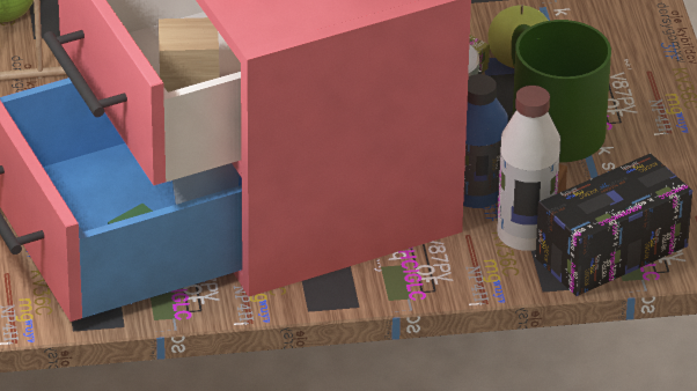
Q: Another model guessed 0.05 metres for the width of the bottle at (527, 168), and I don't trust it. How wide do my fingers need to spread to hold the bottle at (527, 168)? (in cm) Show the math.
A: Depth ≈ 350.2 cm
Endpoints: (501, 166), (557, 169)
Apparent size = sqrt((557 - 501)^2 + (169 - 166)^2) = 56 px
Focal length ≈ 3850 px
Physical size = depth * apparent size / focal length = 350.2 * 56 / 3850 = 5.1 cm
